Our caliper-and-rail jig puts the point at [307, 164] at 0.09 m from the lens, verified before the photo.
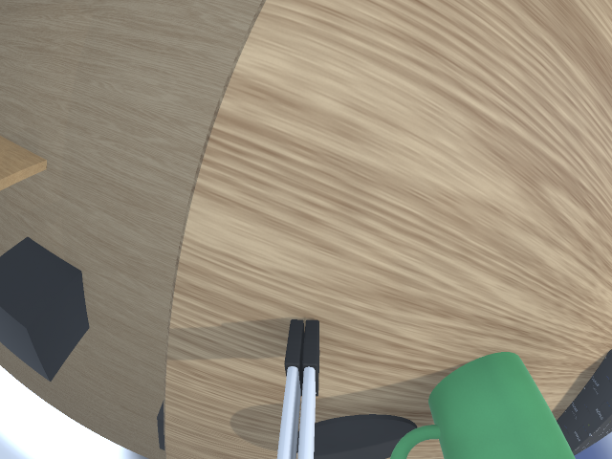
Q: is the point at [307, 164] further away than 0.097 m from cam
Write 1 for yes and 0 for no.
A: 0
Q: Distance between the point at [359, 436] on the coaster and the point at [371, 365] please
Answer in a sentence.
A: It comes to 0.079 m.
